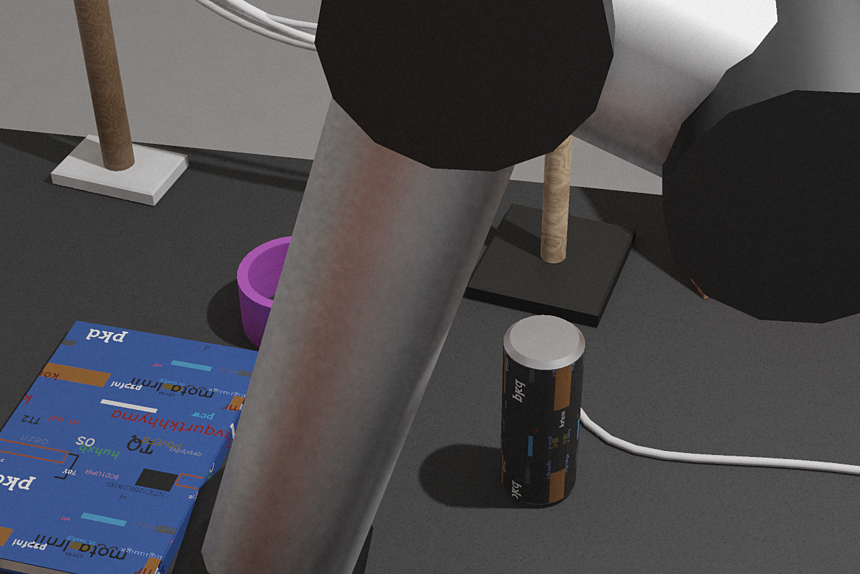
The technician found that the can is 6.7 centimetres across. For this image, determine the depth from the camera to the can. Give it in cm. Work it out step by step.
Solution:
Physical size = 6.7 cm, as given
Edges: (502, 408), (580, 411)
Size in the image = √((580 − 502)² + (411 − 408)²) = 78 px
Focal length ≈ 1490 px
Depth = focal length × physical size ÷ size in the image = 1490 × 6.7 ÷ 78 = 128.0 cm
